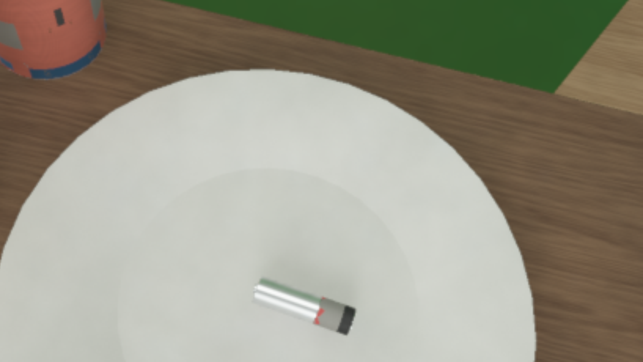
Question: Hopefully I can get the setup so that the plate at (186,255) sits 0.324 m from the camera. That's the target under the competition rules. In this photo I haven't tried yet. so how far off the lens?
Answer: About 0.372 m.

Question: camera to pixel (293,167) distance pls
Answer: 0.403 m, roughly.

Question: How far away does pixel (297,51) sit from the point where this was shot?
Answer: It's about 0.443 m away.

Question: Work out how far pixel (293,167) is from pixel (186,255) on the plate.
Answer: It comes to 0.077 m.

